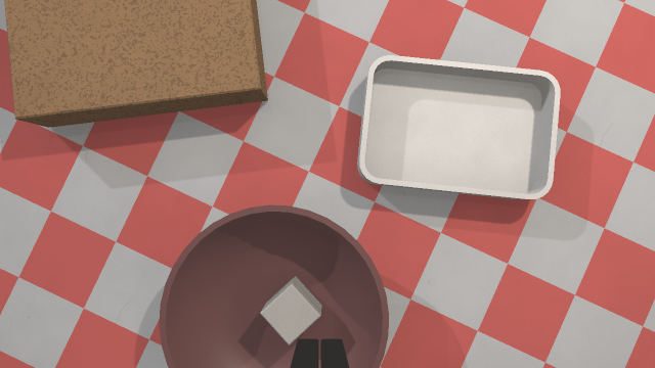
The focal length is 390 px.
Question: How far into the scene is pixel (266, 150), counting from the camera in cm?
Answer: 21.4 cm.

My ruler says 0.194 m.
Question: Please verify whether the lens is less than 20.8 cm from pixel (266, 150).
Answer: Yes.

